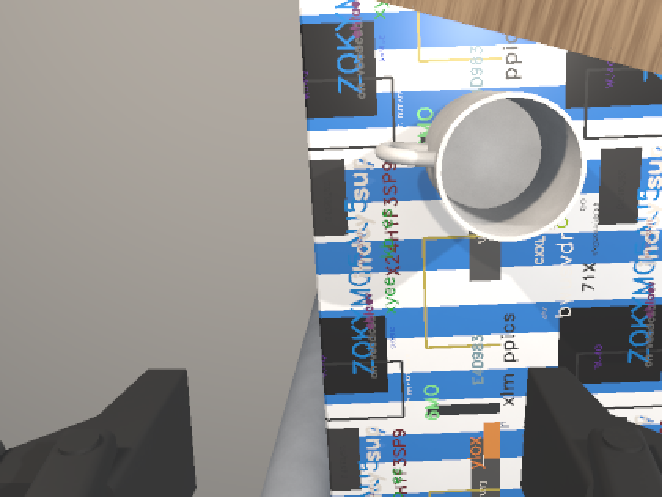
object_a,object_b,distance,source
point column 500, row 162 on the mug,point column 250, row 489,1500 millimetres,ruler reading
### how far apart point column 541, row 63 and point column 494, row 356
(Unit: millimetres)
I get 247 millimetres.

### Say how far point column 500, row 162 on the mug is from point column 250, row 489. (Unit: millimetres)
I get 1500 millimetres.

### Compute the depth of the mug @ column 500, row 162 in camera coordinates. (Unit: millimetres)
Depth: 456 millimetres.

